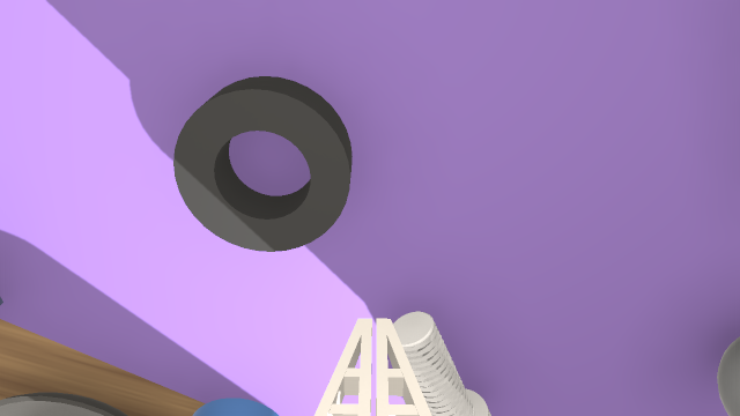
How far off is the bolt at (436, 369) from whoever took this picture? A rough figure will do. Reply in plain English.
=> In camera coordinates, the bolt at (436, 369) has a depth of 20 cm.
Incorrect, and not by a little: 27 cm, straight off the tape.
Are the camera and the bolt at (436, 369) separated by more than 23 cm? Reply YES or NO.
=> YES
